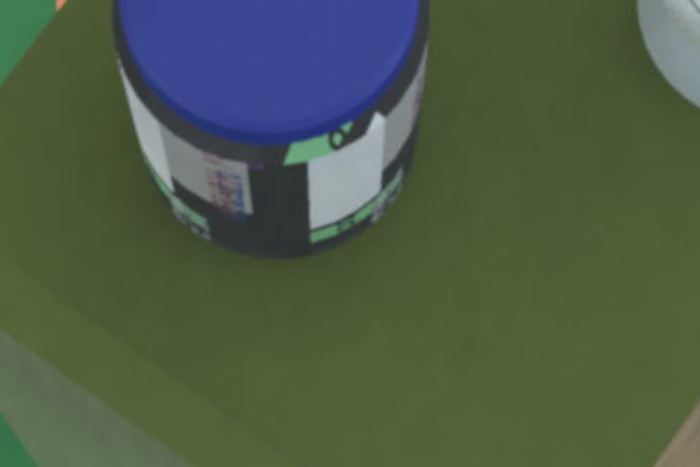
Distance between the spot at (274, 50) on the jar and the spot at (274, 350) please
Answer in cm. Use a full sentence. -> Going straight from the spot at (274, 50) on the jar to the spot at (274, 350) covers 13.6 centimetres.
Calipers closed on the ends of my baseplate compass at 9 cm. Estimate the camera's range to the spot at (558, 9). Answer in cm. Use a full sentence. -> Along the camera's viewing axis, the spot at (558, 9) is 78.5 centimetres out.
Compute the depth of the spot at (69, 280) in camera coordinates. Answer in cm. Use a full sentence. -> Seen from the camera, the spot at (69, 280) lies at a depth of 76.4 centimetres.
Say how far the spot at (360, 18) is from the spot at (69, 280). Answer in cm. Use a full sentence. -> Measured in 3D, the distance from the spot at (360, 18) to the spot at (69, 280) is 15.6 centimetres.
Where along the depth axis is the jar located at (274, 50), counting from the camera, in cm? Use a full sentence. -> The z-distance from the camera to the jar located at (274, 50) is 64.9 centimetres.
